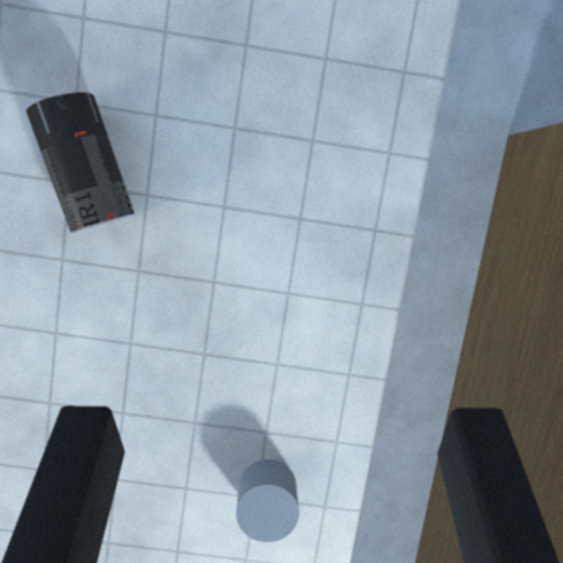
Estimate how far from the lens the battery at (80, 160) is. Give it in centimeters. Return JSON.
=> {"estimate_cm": 25.4}
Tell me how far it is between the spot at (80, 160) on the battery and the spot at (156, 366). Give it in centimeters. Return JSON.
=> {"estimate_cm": 11.9}
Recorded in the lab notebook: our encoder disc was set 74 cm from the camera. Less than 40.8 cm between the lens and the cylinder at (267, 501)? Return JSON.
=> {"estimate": true}
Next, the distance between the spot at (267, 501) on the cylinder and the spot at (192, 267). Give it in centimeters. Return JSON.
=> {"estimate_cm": 13.2}
